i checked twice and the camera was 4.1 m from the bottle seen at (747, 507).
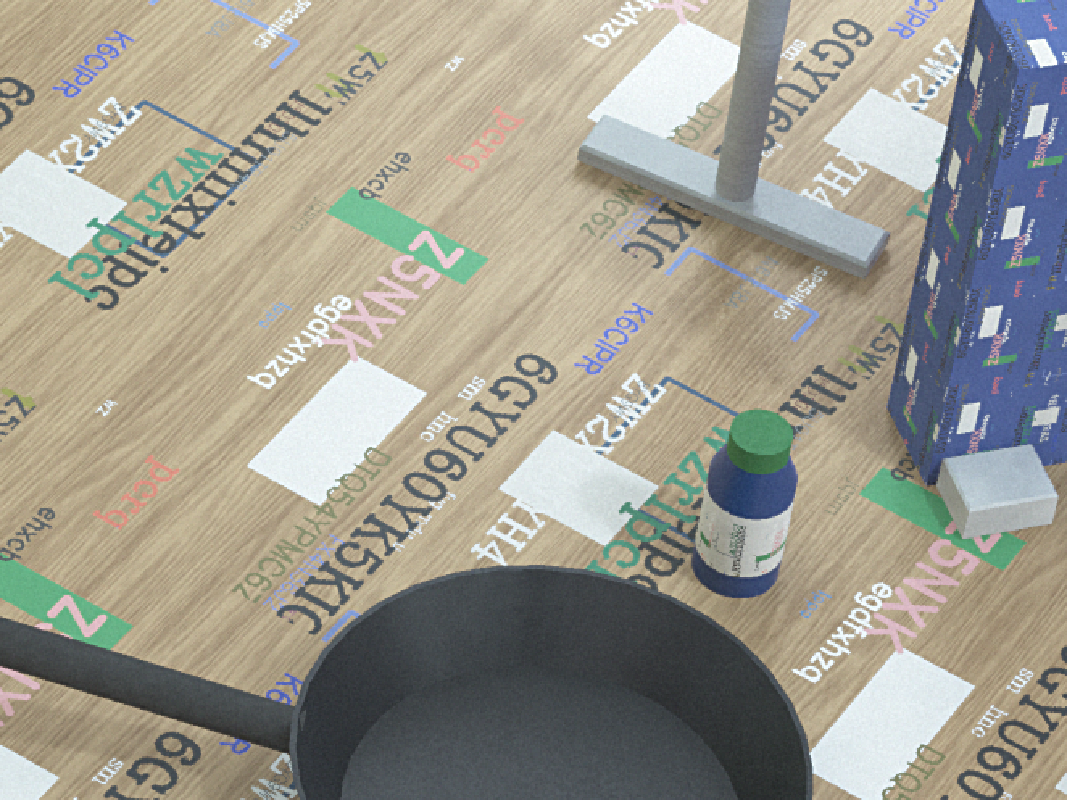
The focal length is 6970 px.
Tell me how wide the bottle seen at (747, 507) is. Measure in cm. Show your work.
Distance from the camera ≈ 410.0 cm (your figure)
Opposite edges: (705, 495), (790, 512)
Span in pixels = √((790 − 705)² + (512 − 495)²) = 87 px
Real span = distance from the camera × span in pixels / focal length = 410.0 × 87 / 6970 = 5.1 cm
